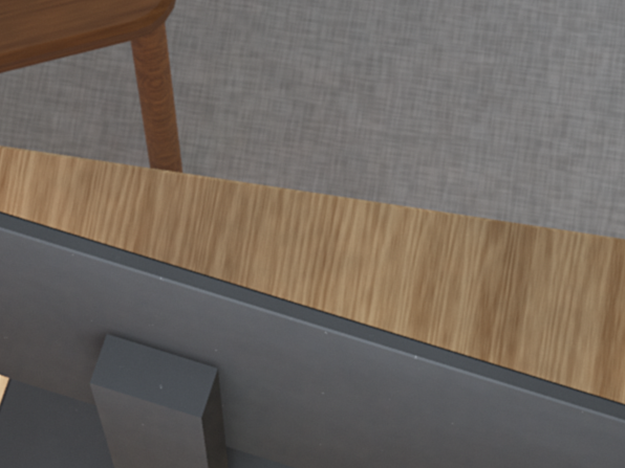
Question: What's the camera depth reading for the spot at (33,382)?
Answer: 1.52m.

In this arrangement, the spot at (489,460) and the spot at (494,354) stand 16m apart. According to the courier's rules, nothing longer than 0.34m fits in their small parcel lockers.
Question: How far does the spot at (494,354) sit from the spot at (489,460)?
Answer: It looks closer to 0.28m, so I'd double-check that 16m.

